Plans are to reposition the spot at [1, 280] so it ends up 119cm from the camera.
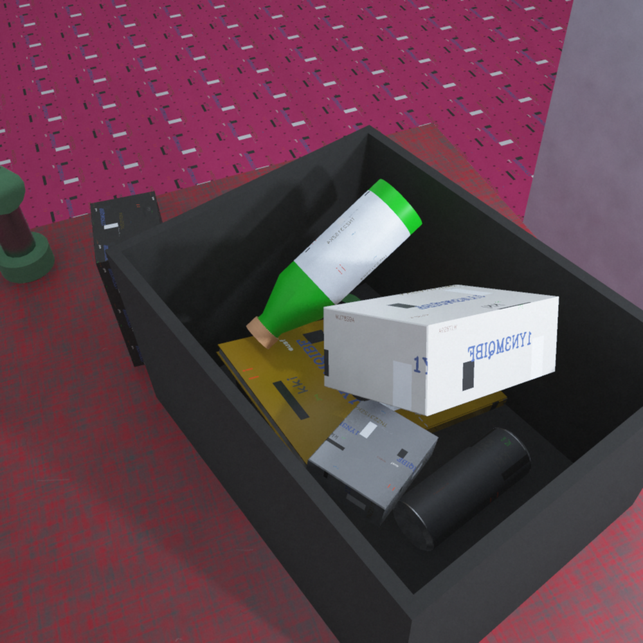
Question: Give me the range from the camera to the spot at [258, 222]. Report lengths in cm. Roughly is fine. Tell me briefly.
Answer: The spot at [258, 222] is at a depth of 71cm.

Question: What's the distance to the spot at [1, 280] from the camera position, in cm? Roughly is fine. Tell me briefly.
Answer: The depth at the spot at [1, 280] is 92cm.

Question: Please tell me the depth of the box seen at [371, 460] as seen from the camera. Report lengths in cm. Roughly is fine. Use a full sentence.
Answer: In camera coordinates, the box seen at [371, 460] has a depth of 55cm.

